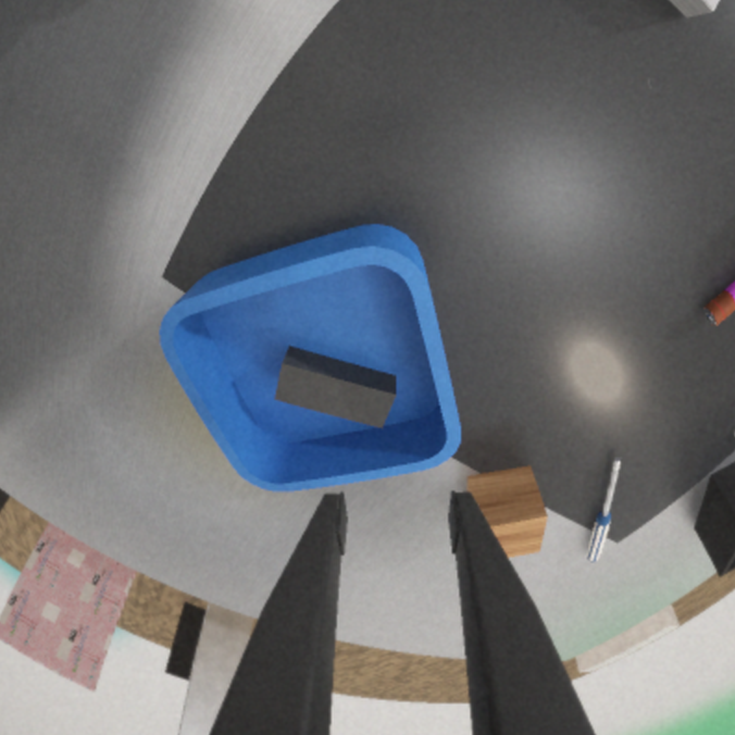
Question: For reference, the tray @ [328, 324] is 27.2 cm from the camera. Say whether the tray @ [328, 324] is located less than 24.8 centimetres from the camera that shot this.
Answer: No

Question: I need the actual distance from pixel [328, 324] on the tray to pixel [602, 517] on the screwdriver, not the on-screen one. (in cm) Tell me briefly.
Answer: 35.9 centimetres

